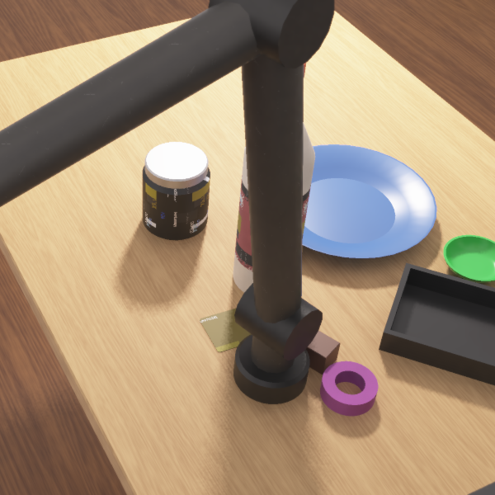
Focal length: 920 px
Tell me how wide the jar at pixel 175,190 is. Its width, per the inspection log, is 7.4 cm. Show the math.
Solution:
Physical span = 7.4 cm (as stated)
There's nothing to calculate: the width is 7.4 cm.
